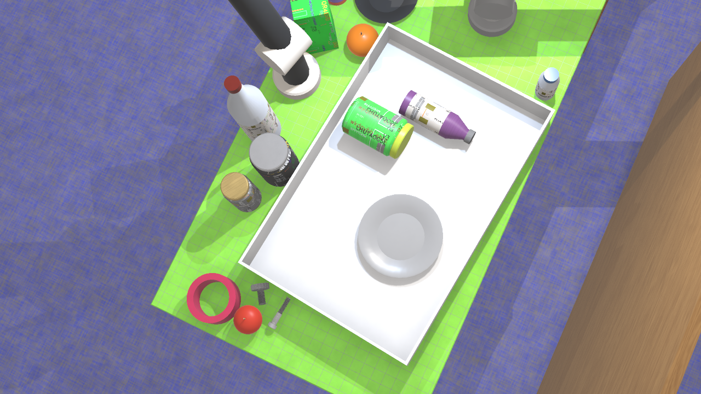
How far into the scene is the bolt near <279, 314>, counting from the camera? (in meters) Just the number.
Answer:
1.72
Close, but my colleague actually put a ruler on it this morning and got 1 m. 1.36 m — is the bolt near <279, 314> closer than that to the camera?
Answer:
Yes.
